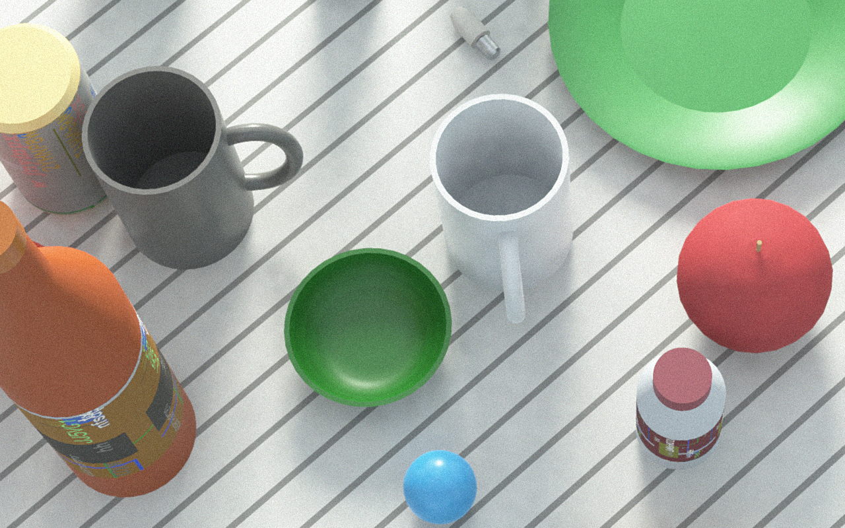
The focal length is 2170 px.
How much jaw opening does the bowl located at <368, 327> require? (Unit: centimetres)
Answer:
9.3 cm
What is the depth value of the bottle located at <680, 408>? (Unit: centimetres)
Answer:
110.6 cm
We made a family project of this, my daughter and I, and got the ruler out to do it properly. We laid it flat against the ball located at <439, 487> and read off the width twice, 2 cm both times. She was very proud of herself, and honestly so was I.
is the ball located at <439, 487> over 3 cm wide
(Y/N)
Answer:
N
